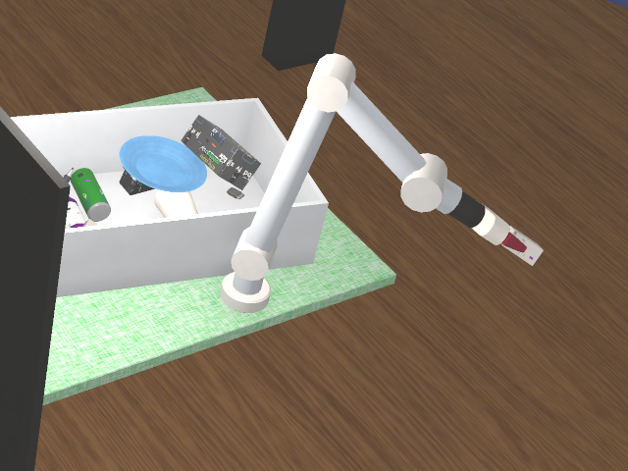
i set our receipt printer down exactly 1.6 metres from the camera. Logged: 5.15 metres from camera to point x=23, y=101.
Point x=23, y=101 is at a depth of 5.15 metres.
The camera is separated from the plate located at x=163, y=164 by 3.32 metres.
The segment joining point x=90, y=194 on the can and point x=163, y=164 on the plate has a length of 0.17 metres.
